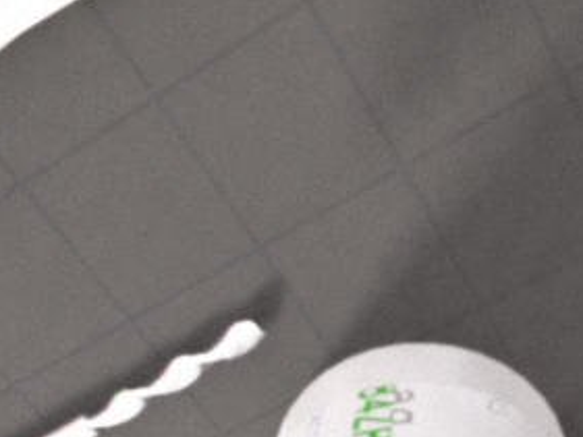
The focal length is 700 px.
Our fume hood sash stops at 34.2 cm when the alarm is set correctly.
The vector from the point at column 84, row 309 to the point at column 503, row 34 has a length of 8.9 cm.
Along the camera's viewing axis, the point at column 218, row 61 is 12.1 cm out.
